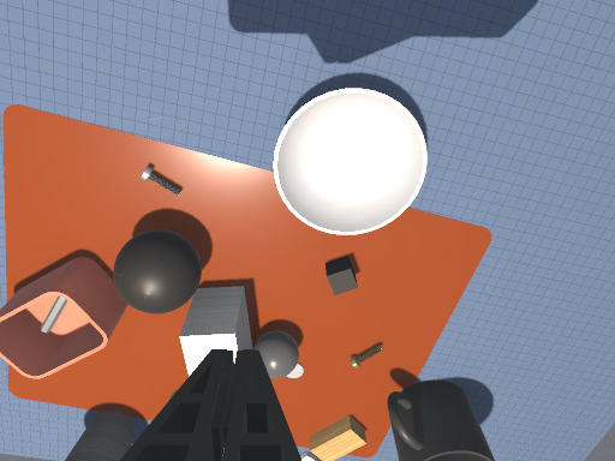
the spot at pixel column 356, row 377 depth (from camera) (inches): 18
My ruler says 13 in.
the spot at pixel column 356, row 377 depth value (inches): 13
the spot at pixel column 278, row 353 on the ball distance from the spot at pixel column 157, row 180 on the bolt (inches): 5
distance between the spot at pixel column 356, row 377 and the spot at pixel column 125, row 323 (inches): 7
